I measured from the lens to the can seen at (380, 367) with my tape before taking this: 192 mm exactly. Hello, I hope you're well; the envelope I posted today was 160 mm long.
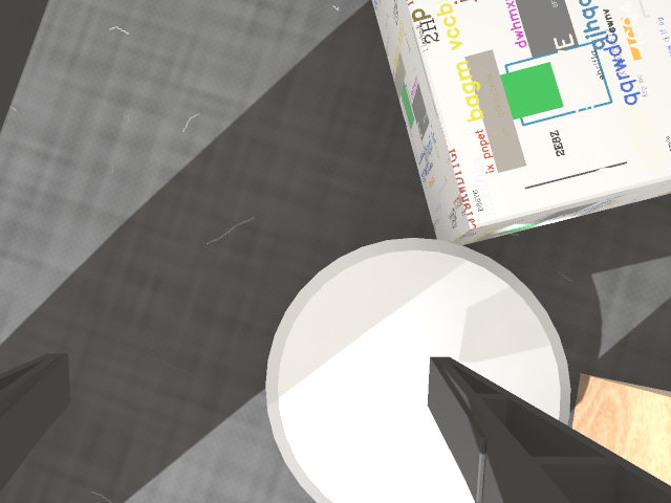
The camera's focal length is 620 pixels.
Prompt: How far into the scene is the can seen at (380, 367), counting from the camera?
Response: The answer is 192 mm.

